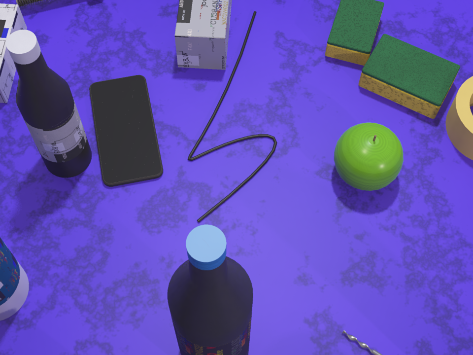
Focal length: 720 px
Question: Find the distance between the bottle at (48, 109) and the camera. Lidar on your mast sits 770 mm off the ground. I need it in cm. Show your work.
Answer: Physical span ≈ 5.8 cm
Edge pixels: (22, 114), (70, 91)
Apparent span = sqrt((70 - 22)^2 + (114 - 91)^2) = 53 px
Depth = focal length * physical span / apparent span = 720 * 5.8 / 53 = 78.8 cm
